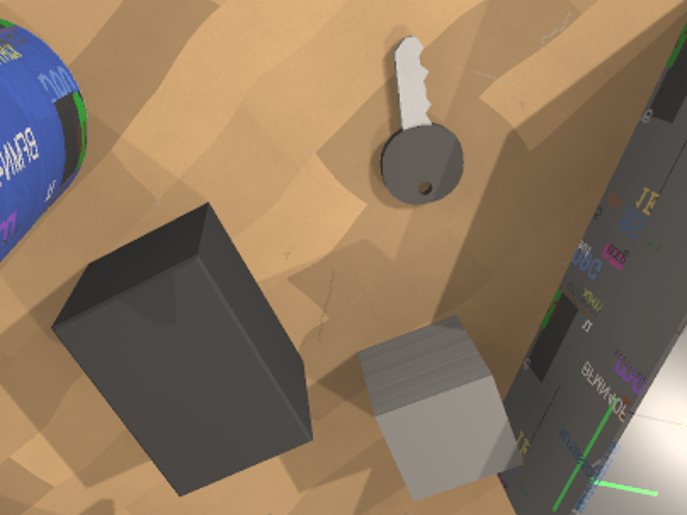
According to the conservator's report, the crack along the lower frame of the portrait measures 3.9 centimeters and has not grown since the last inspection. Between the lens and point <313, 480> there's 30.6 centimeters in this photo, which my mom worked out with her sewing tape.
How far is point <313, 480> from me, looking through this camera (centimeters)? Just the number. 30.6
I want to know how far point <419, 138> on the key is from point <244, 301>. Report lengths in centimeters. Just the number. 8.8
